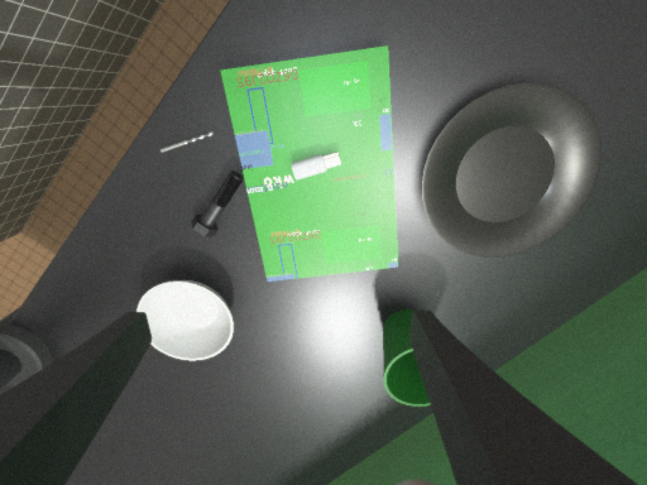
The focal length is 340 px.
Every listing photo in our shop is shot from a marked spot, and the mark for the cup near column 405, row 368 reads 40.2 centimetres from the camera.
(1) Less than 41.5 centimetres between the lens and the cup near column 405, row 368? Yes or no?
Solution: Yes
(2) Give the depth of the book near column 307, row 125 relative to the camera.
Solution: About 30.6 centimetres
